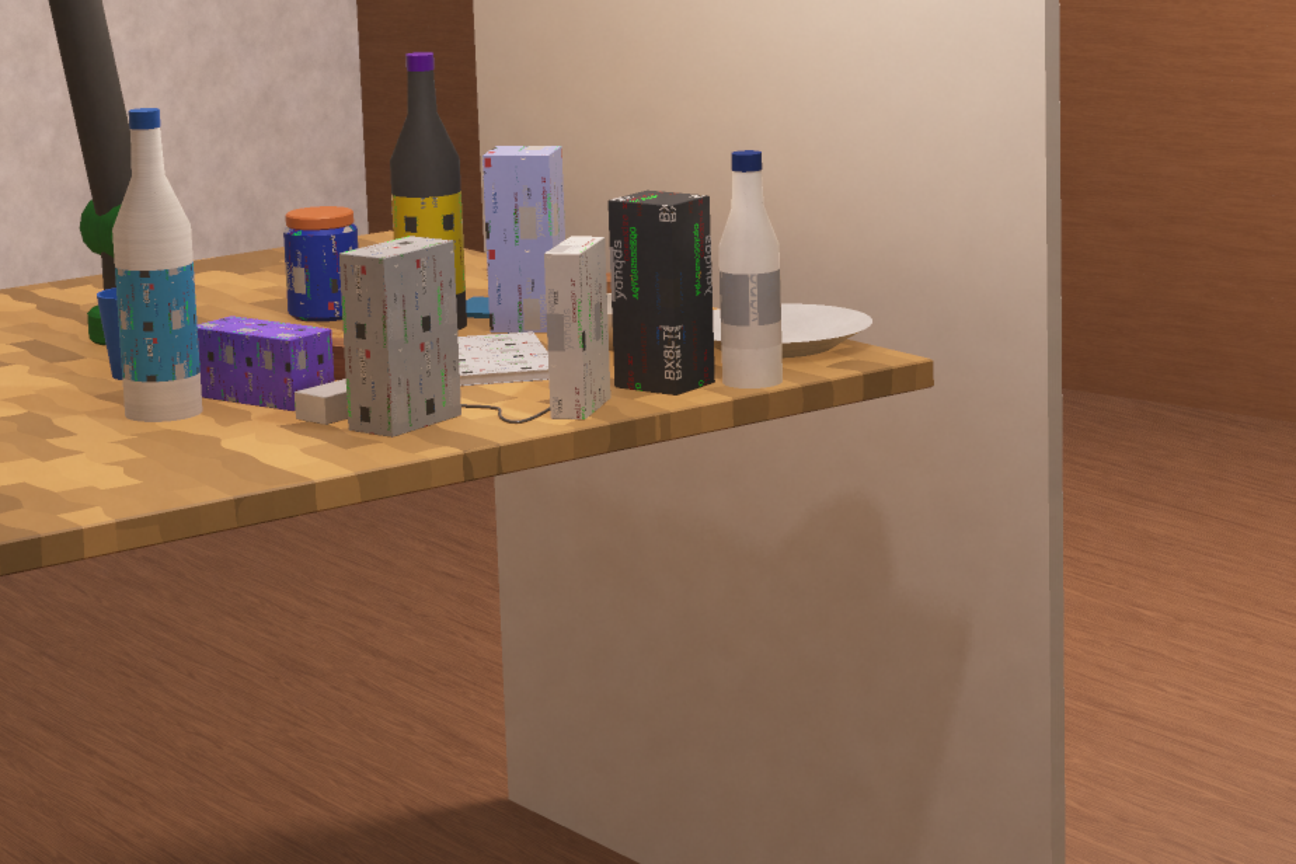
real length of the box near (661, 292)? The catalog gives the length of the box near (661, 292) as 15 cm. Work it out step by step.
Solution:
Actual size = 15.0 cm (as stated)
No estimate is needed, so the answer is 15.0 cm.
